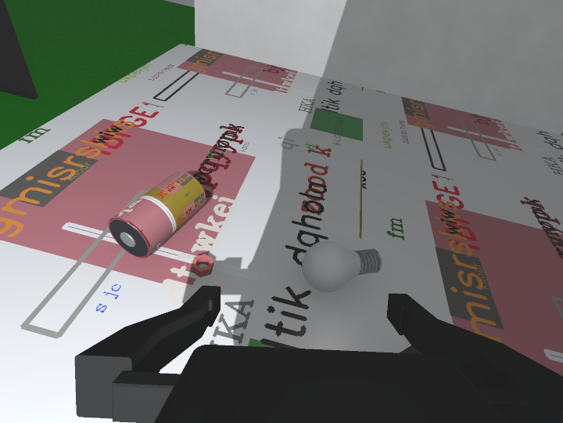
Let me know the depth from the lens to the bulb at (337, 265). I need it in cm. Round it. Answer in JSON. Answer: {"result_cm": 20}
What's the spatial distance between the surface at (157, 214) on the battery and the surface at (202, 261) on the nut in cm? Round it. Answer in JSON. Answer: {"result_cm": 4}
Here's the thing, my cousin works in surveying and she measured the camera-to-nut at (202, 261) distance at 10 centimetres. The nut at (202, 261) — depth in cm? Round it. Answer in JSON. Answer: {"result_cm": 10}
